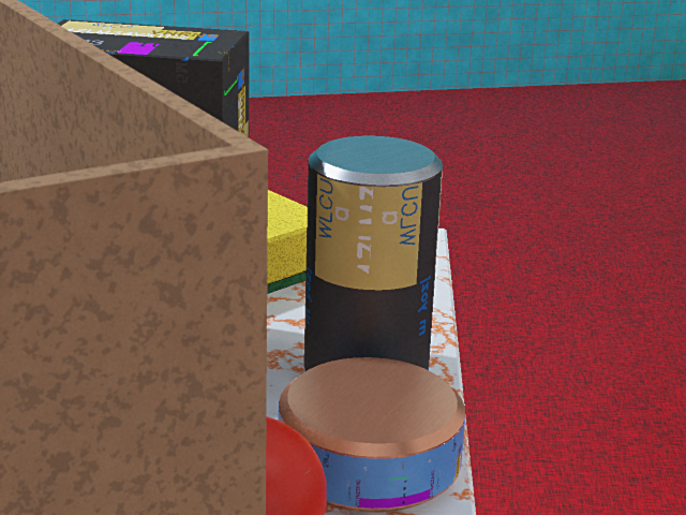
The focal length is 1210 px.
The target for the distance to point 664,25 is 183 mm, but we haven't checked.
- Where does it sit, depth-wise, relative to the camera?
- I'd say 3663 mm.
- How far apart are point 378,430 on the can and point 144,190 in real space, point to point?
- 272 mm or so.
